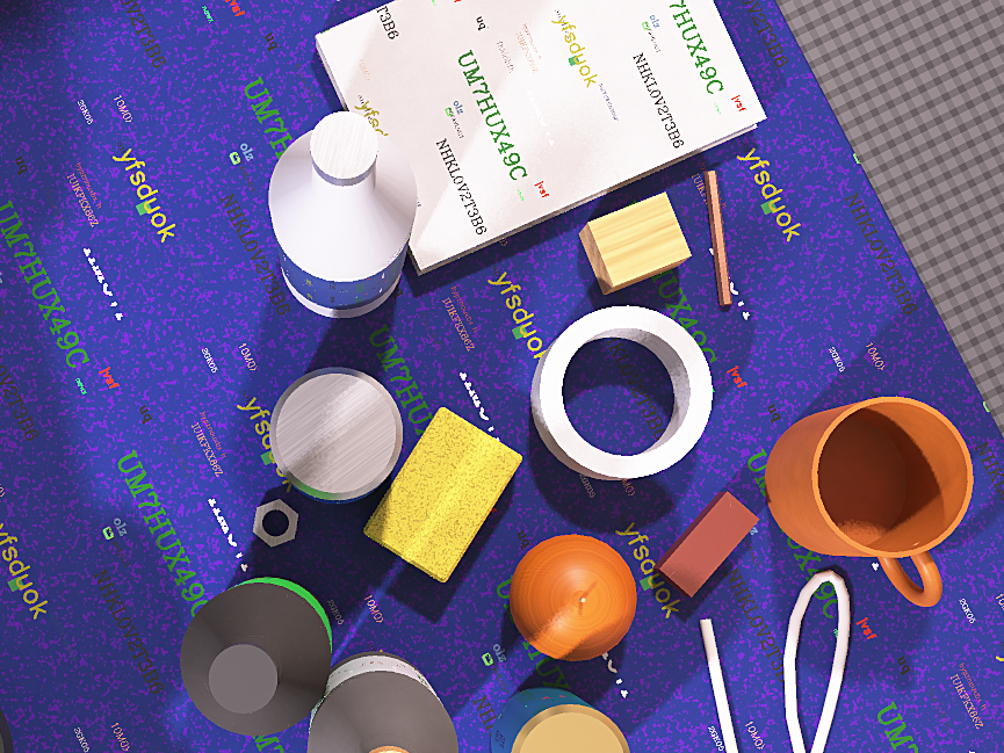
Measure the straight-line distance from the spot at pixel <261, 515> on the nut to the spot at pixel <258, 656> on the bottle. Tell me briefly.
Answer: Looks like 295 mm.
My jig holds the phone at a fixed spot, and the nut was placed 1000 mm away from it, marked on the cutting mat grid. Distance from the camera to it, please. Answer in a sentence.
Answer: The camera is 1000 mm from the nut.
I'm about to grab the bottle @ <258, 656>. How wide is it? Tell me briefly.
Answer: 73 mm
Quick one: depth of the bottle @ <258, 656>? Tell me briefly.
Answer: 718 mm from the camera.
